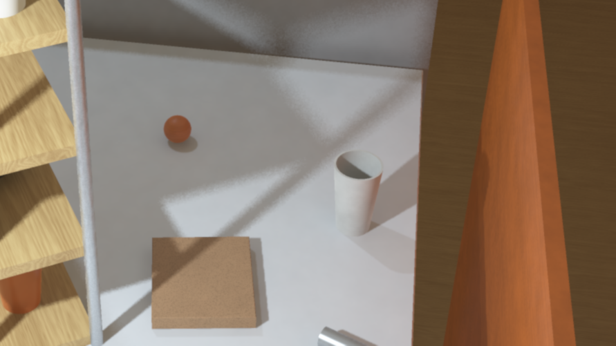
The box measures 0.13m across.
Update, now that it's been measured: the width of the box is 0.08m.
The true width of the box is 0.08m.
